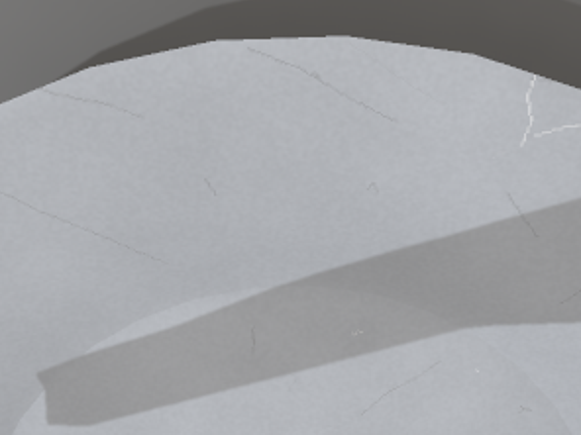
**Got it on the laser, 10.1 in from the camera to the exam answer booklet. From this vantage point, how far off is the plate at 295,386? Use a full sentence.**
The camera depth at the plate at 295,386 is 5.5 in.

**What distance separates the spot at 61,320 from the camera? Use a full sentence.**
Measured from the camera, the spot at 61,320 is 5.2 in away.

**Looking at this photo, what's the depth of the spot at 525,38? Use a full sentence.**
The depth of the spot at 525,38 is 5 in.

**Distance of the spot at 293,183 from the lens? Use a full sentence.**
The depth of the spot at 293,183 is 4.8 in.

